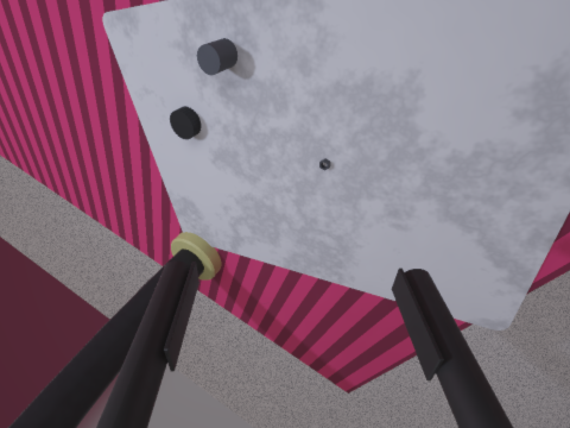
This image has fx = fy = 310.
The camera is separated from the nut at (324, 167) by 30.5 centimeters.
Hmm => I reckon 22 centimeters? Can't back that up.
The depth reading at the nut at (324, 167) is 30.5 centimeters.
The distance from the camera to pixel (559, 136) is 21.5 centimeters.
